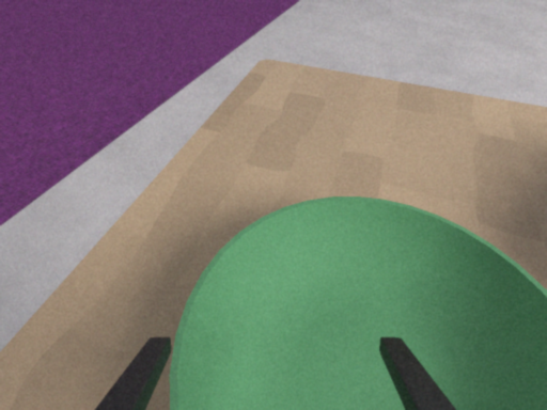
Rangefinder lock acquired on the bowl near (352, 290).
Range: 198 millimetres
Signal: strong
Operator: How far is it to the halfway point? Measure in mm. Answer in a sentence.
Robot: Going by the figure you gave, it's 99 millimetres.
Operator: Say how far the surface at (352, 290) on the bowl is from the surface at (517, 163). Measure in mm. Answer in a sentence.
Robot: It comes to 216 millimetres.
